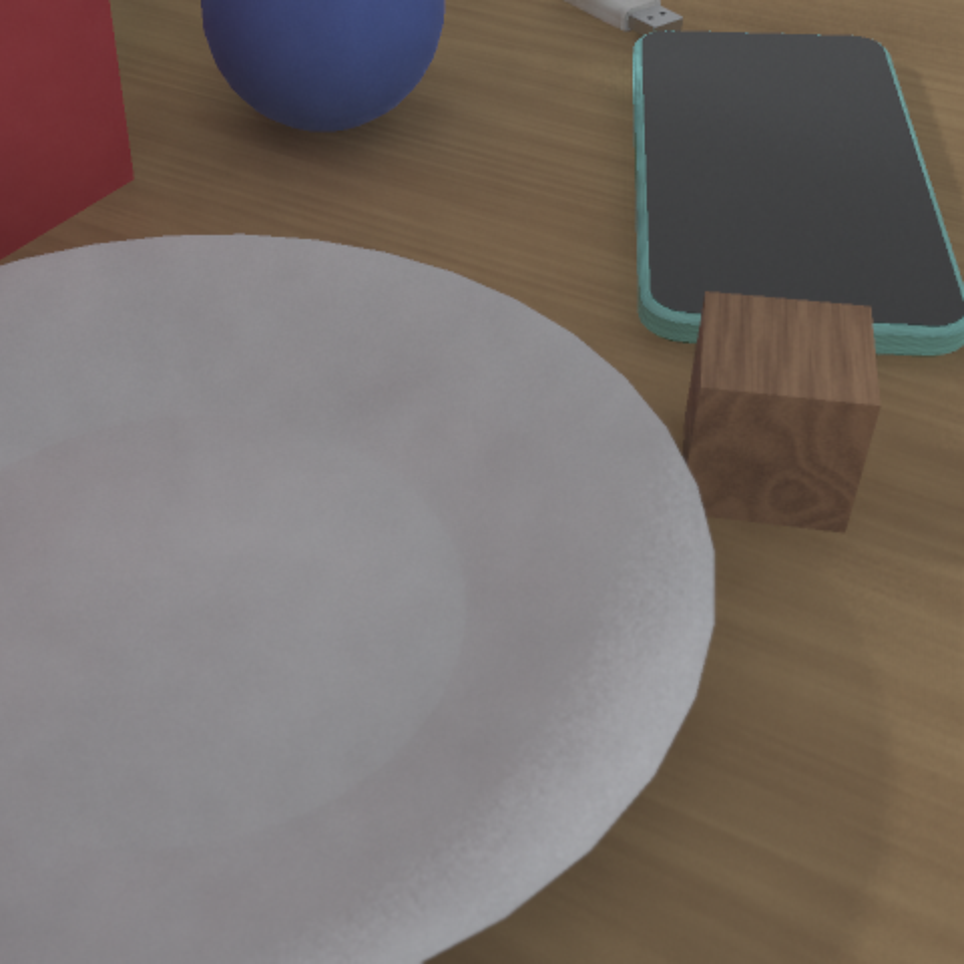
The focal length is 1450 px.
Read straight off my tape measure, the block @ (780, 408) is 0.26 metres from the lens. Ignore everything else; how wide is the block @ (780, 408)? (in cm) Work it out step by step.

Distance = 26.0 cm (your figure)
Opposite edges: (686, 399), (874, 421)
Size in the image = sqrt((874 - 686)^2 + (421 - 399)^2) = 189 px
Real size = distance * size in the image / focal length = 26.0 * 189 / 1450 = 3.4 cm
